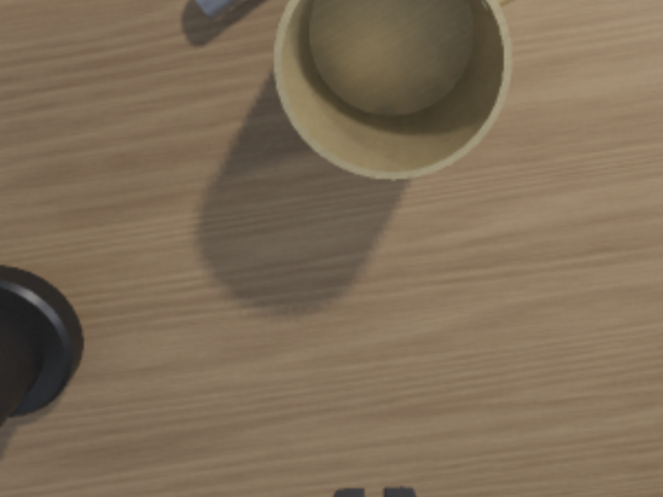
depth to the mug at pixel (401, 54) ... 38.5 cm.
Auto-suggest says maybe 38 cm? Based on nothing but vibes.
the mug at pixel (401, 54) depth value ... 38.5 cm.
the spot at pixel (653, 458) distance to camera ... 47.1 cm.
